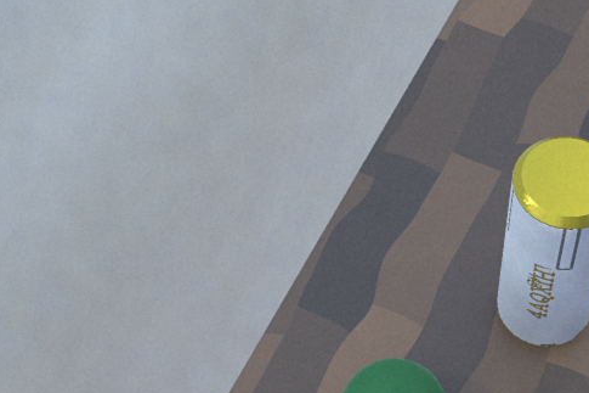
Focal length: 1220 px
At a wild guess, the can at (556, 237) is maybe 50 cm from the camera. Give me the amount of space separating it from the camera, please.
56.8 cm.
